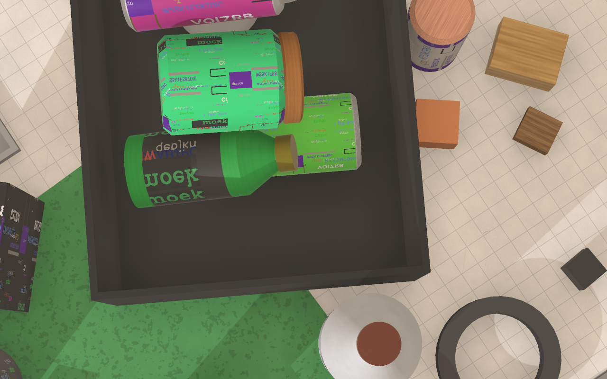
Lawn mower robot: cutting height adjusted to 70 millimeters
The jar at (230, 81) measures 77 millimeters across.
